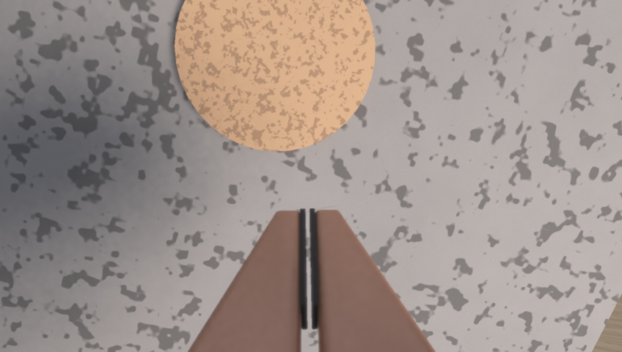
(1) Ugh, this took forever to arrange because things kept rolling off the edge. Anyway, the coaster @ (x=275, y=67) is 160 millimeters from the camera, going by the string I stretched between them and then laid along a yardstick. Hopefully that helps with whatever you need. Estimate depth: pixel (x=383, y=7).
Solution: 162 millimeters
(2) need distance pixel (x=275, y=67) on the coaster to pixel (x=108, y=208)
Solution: 81 millimeters
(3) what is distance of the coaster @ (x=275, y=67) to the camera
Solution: 160 millimeters
